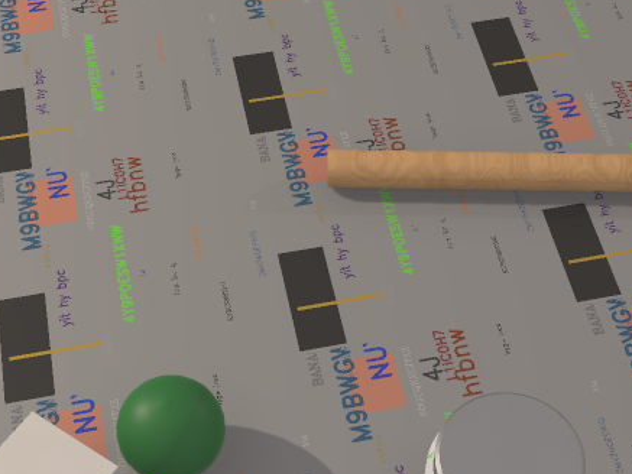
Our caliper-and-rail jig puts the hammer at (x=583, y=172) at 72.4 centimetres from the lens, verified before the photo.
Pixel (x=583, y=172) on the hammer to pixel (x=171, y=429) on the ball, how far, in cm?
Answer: about 29 centimetres
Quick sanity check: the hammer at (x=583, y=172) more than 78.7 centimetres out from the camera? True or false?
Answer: false
